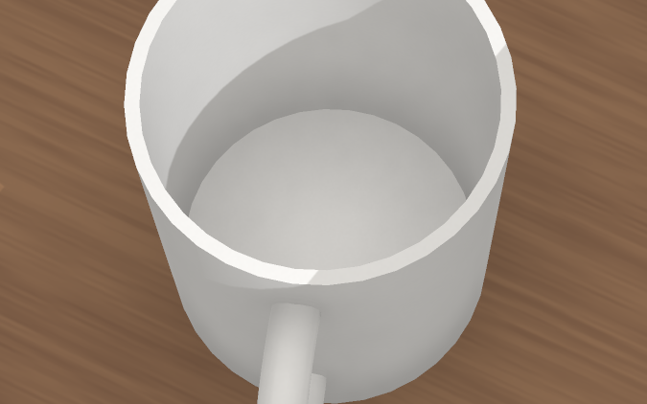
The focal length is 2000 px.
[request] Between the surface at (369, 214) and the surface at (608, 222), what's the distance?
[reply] around 5.9 cm
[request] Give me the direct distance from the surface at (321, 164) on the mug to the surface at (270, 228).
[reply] around 2.1 cm
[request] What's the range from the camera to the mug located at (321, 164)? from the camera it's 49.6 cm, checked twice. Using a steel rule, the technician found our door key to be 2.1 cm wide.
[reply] 49.6 cm
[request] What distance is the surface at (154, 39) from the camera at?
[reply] around 40.1 cm
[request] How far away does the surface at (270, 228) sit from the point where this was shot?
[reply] around 49.1 cm
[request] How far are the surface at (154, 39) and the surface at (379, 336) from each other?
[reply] around 8.1 cm
